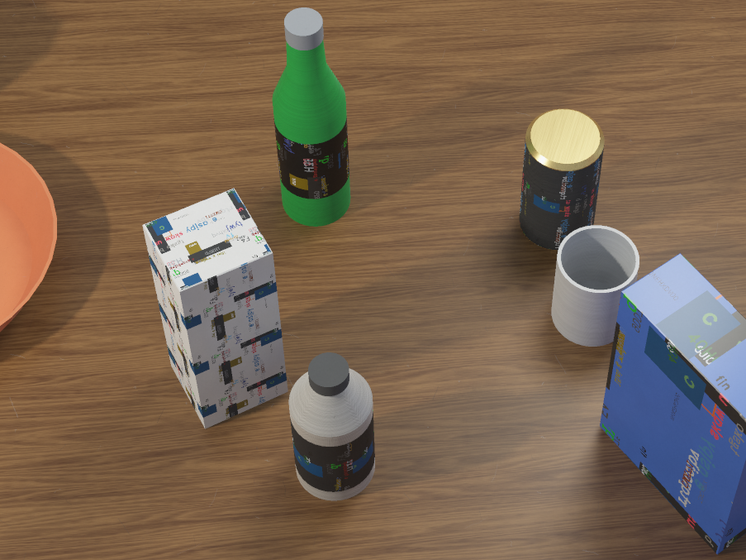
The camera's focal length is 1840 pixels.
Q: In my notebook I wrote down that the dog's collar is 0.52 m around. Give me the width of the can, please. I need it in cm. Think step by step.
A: Depth ≈ 154.1 cm
Opposite edges: (522, 174), (598, 184)
Size in pixels = √((598 − 522)² + (184 − 174)²) = 77 px
True size = depth × size in pixels / focal length = 154.1 × 77 / 1840 = 6.4 cm
